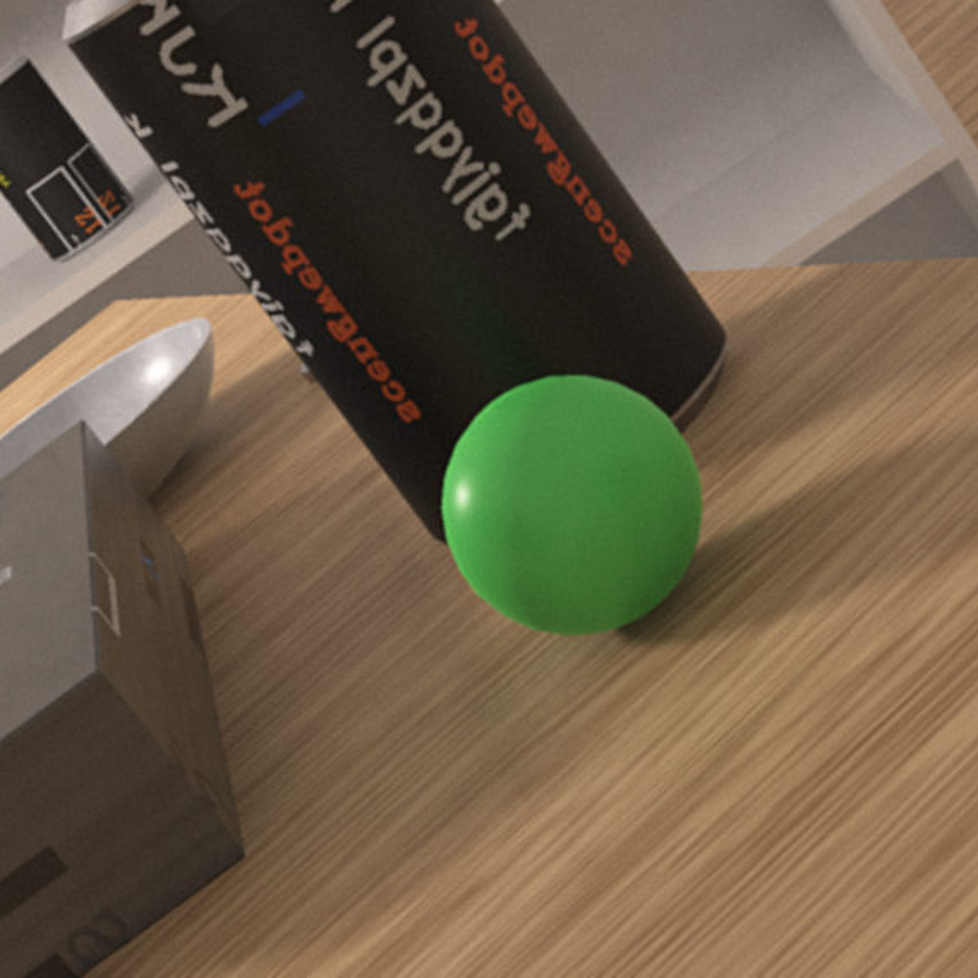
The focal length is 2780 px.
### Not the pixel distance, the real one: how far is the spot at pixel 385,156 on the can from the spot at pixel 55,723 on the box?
10.9 cm

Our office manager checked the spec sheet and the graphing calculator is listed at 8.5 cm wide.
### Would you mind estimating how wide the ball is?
3.9 cm

